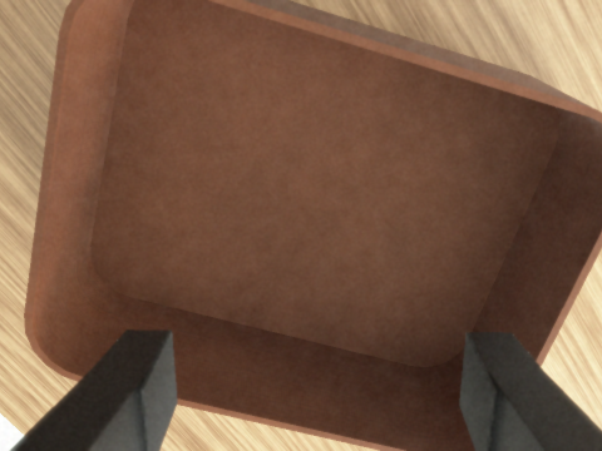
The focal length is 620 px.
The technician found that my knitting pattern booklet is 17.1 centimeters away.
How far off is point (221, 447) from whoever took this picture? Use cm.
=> 24.8 centimeters
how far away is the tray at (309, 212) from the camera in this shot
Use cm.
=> 20.5 centimeters
